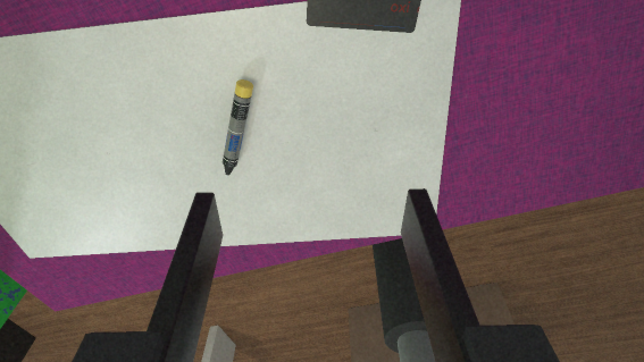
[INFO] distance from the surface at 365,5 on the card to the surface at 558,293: 1686 mm.
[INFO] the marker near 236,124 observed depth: 349 mm.
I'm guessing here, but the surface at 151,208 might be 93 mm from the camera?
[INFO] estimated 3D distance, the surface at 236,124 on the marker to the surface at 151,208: 164 mm.
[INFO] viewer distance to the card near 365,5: 301 mm.
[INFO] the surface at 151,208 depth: 433 mm.
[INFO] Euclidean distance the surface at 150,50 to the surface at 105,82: 56 mm.
